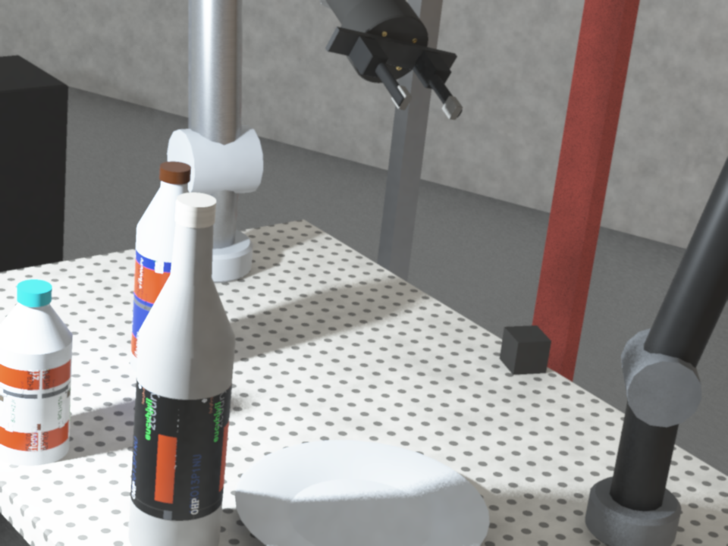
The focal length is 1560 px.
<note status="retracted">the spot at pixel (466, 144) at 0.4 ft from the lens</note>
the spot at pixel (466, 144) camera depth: 15.9 ft.
